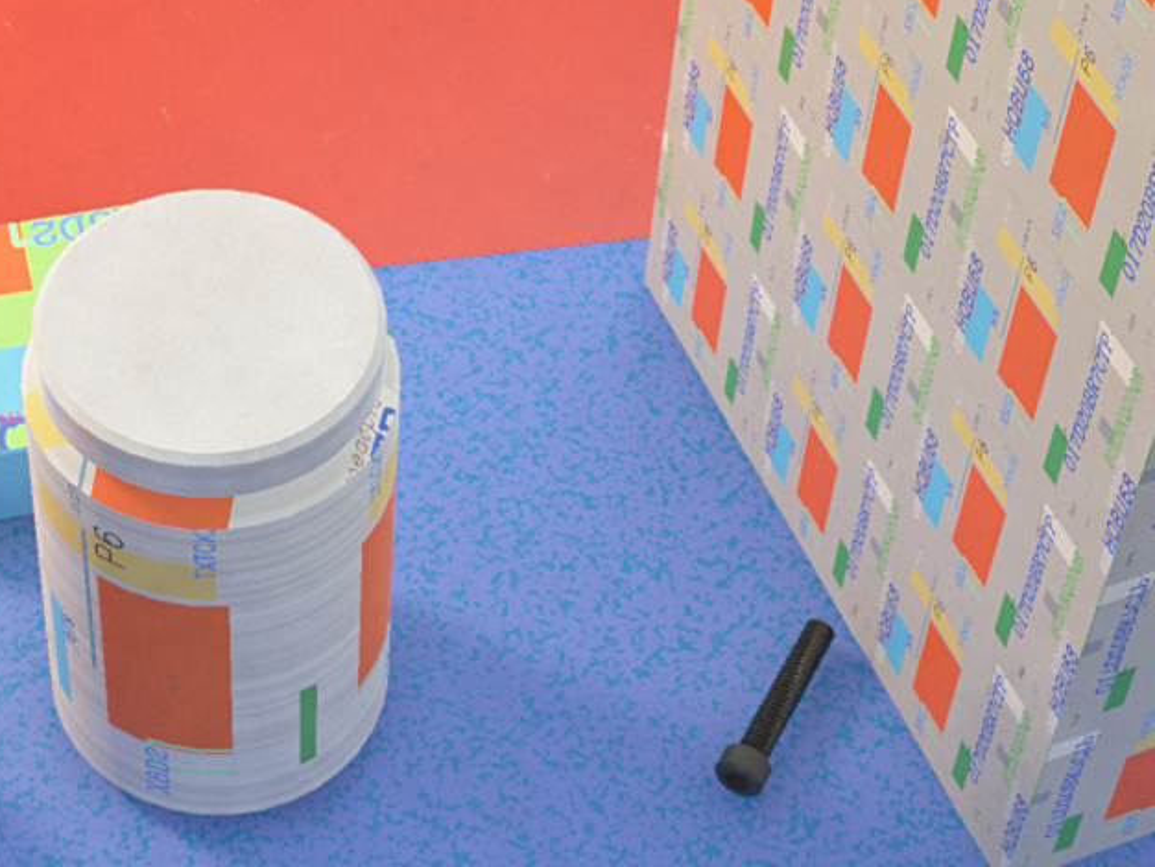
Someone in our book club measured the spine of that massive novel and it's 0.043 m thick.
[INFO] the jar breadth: 0.08 m
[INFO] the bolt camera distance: 0.765 m
